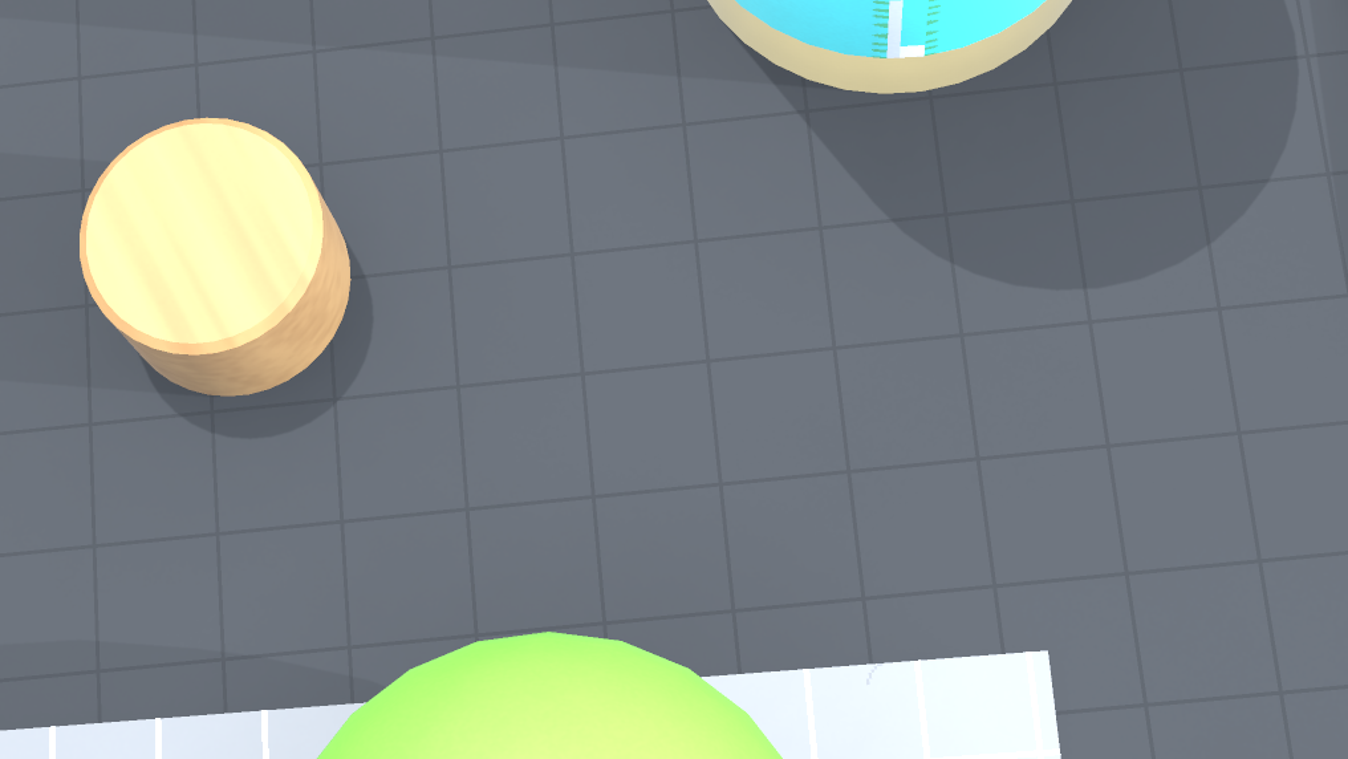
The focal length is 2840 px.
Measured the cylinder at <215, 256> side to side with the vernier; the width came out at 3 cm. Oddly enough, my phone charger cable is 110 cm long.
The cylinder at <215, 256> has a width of 3 cm.
